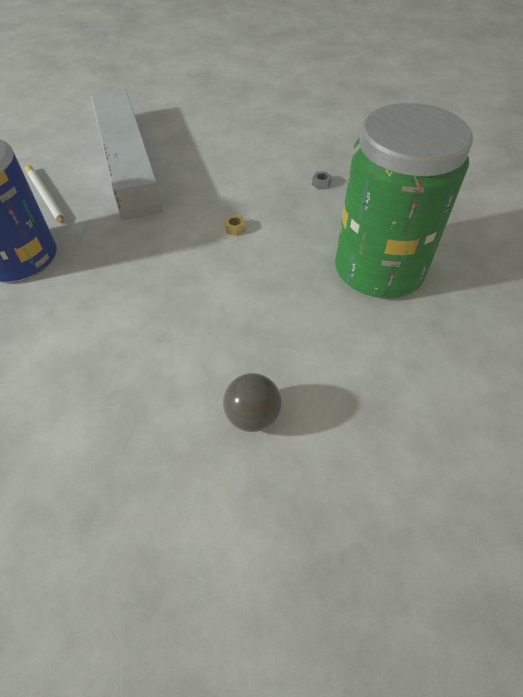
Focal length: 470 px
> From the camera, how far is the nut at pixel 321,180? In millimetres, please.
524
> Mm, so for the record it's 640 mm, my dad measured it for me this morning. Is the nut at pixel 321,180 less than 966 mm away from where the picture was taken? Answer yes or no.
Yes.
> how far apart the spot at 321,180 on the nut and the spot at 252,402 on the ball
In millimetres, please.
382
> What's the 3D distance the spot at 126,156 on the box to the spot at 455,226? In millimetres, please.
439
